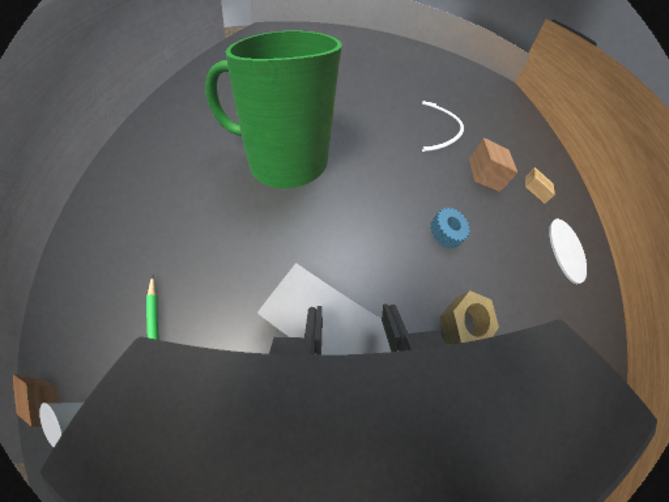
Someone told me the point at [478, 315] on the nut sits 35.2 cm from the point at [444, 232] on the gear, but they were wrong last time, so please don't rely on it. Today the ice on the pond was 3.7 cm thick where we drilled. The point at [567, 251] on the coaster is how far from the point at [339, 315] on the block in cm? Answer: It comes to 31.1 cm.
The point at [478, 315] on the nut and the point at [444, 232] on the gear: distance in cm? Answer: I'd say 7.3 cm.
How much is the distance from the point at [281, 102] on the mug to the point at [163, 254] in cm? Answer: Somewhere around 14.8 cm.
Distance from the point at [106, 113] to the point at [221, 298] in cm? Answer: About 50.3 cm apart.
